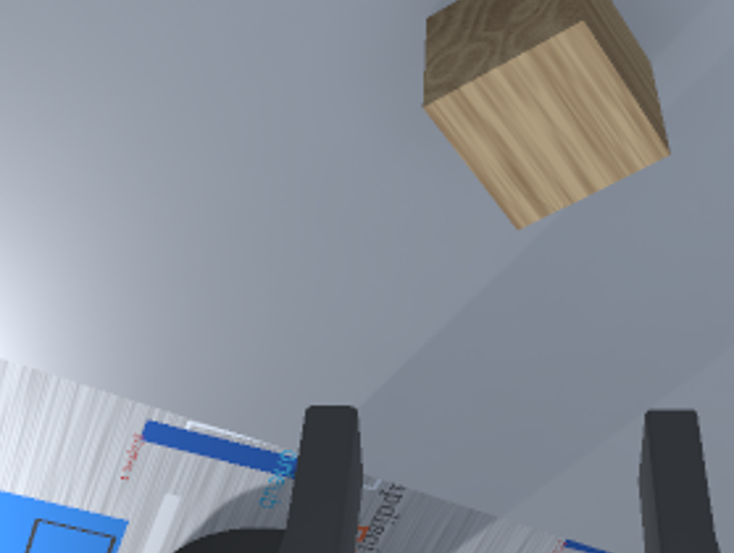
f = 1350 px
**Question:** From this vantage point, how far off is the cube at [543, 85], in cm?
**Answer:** Approx. 33 centimetres.

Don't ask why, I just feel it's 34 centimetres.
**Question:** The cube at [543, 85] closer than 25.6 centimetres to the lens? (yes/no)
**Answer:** No.

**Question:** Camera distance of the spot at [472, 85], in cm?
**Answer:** Approx. 33.2 centimetres.

